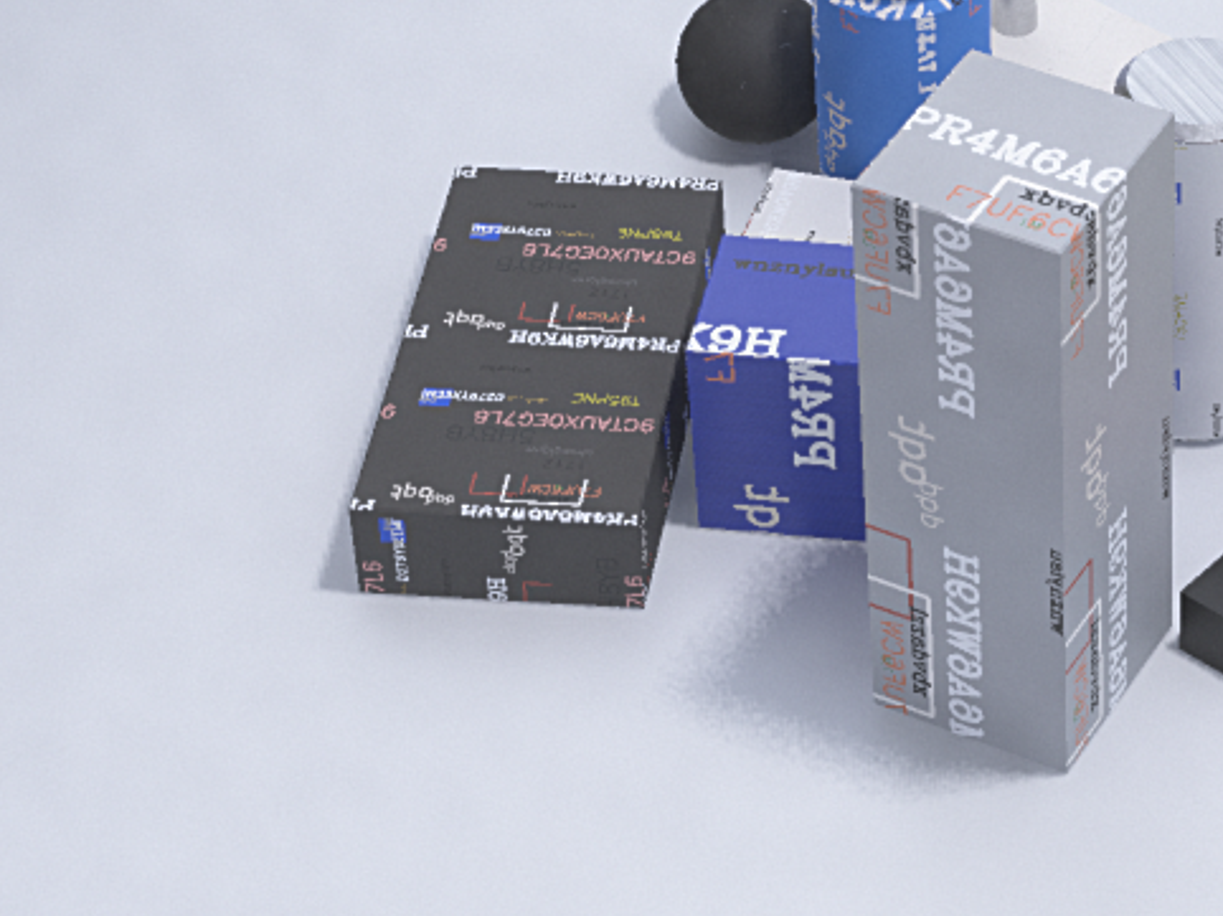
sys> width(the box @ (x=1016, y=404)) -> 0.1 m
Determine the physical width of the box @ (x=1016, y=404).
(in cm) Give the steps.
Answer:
True span = 10.0 cm (from the question)
Answer: 10.0 cm
